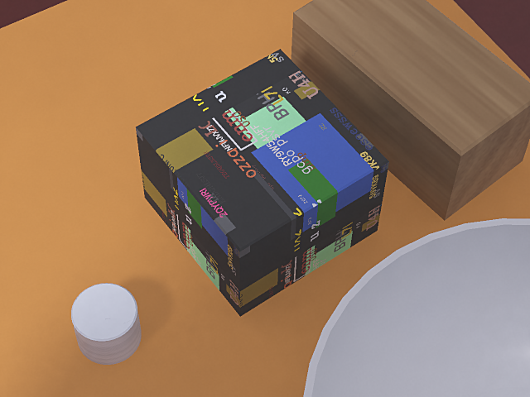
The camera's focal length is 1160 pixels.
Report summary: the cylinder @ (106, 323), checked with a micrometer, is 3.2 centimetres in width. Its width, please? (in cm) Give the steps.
Physical size ~ 3.2 cm (as stated)
No estimate is needed, so the answer is 3.2 cm.
